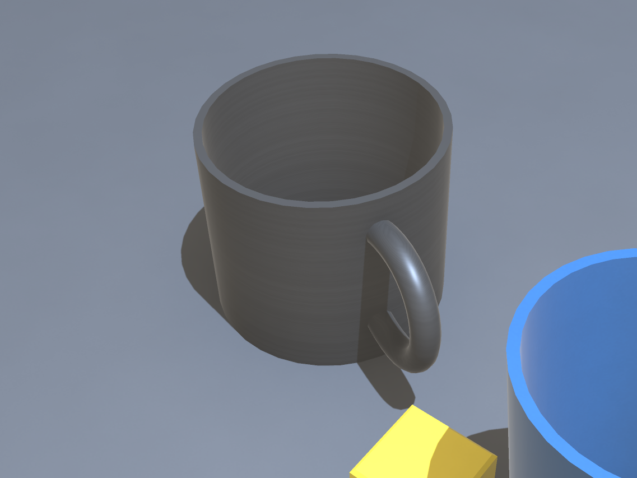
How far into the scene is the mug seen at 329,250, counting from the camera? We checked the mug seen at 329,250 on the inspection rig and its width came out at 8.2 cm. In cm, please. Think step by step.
True span ≈ 8.2 cm (as stated)
Edge pixels: (204, 203), (447, 217)
Span in the image = √((447 - 204)² + (217 - 203)²) = 243 px
Focal length ≈ 960 px
Depth = focal length · true span / span in the image = 960 · 8.2 / 243 = 32.4 cm
